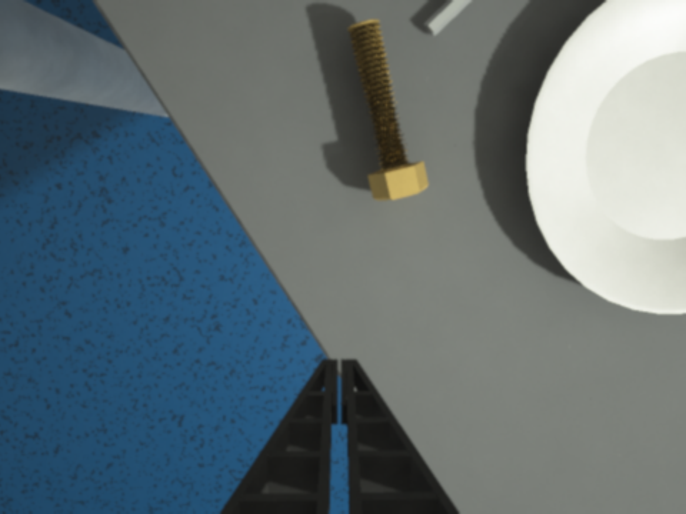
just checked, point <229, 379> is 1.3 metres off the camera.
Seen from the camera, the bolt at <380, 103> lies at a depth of 0.262 metres.
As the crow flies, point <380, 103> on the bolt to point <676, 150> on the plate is 0.165 metres.
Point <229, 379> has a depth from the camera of 1.3 metres.
